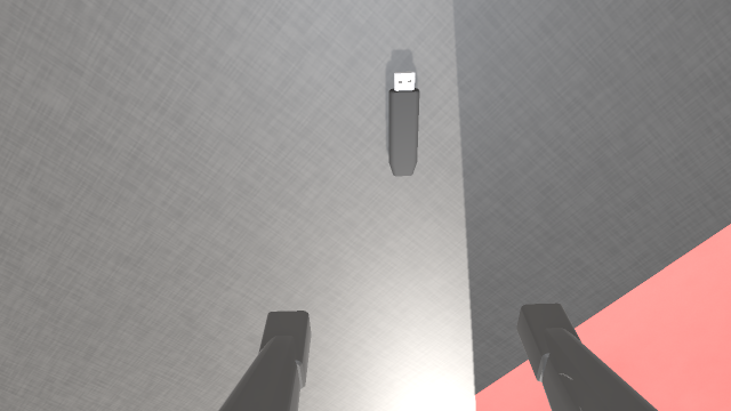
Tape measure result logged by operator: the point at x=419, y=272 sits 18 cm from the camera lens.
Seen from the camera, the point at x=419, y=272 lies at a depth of 18 cm.
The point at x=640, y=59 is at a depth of 14 cm.
